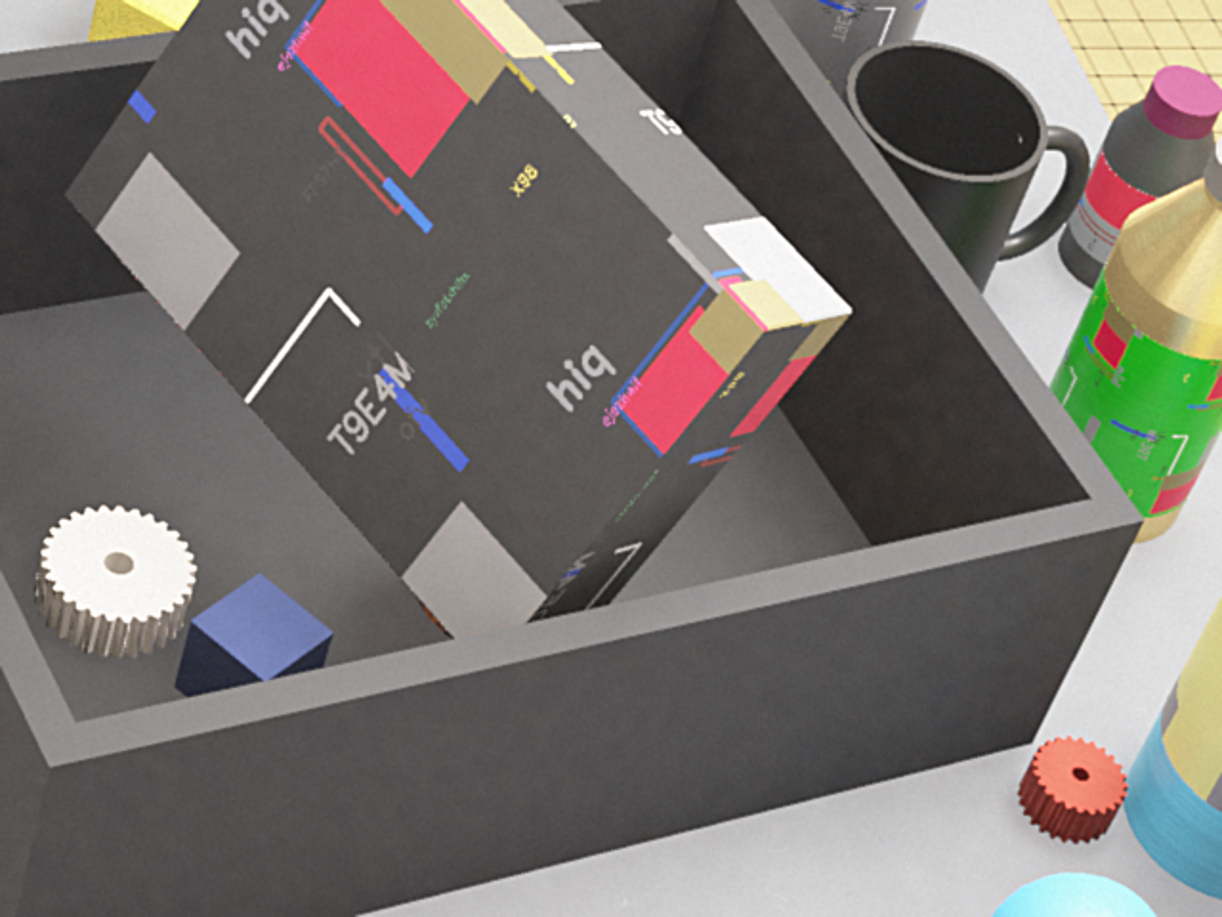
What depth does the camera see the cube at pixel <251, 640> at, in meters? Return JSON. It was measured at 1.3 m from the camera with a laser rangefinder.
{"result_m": 1.3}
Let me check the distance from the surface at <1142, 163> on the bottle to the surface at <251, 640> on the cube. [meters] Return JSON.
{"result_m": 0.45}
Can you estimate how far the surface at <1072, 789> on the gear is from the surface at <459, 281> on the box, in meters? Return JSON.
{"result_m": 0.3}
